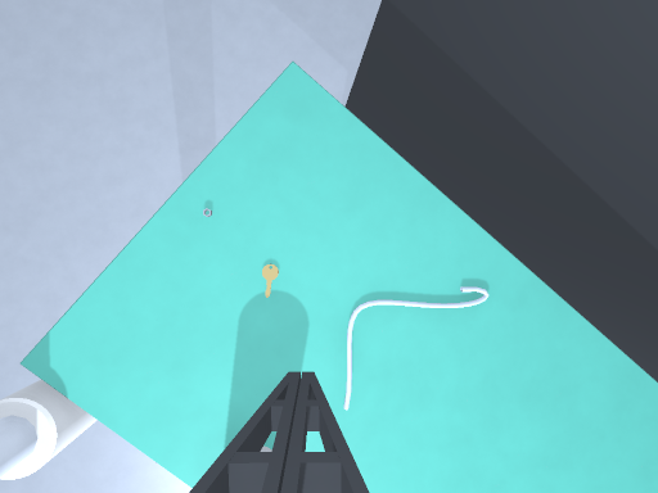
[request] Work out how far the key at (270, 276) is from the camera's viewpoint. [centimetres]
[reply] Around 38.3 cm.
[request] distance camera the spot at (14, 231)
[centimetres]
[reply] It's about 103.2 cm away.
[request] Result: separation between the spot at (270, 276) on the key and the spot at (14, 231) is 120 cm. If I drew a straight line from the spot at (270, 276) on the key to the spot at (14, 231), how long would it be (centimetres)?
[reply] It comes to 120 cm.
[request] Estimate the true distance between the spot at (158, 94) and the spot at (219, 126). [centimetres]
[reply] It comes to 24 cm.
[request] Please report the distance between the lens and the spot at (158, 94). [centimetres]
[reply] The depth is 109.5 cm.
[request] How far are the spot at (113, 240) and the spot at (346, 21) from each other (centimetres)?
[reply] I get 121.1 cm.
